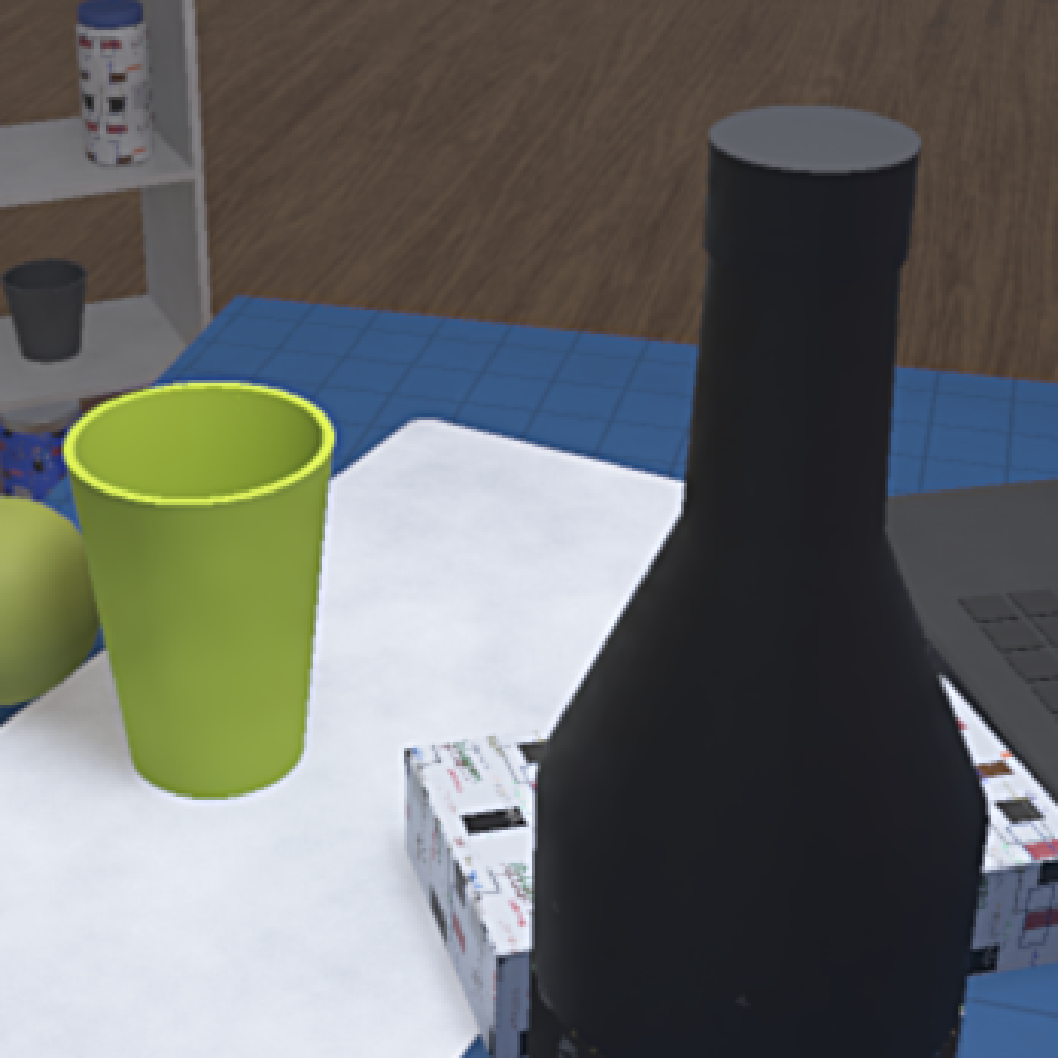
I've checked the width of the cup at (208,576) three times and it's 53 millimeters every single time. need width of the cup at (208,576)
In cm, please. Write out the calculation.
True size ≈ 5.3 cm (given)
So the width is 5.3 cm.
